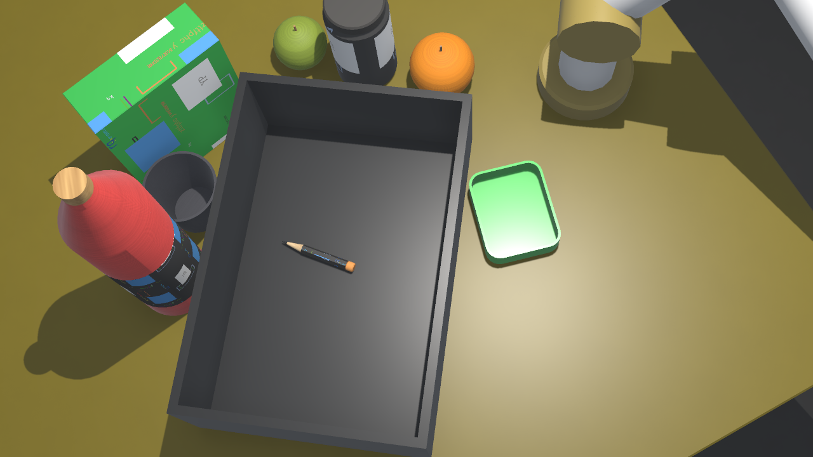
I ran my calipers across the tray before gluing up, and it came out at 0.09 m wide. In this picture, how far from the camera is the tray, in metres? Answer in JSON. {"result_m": 1.103}
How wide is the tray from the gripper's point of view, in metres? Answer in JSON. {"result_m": 0.09}
